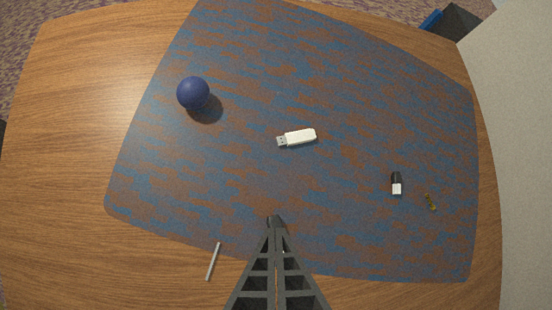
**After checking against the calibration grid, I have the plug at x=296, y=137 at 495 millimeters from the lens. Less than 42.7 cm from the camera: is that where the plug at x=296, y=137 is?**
no

